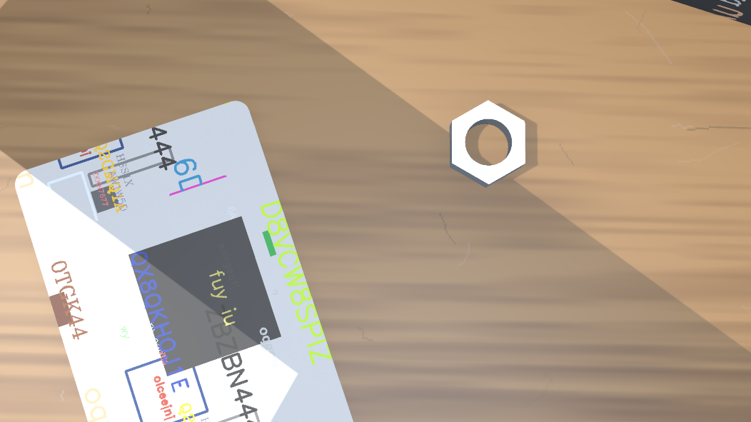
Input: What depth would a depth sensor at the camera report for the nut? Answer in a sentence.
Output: It's 0.306 meters away.
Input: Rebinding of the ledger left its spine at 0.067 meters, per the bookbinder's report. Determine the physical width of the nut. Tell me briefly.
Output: About 0.016 meters.
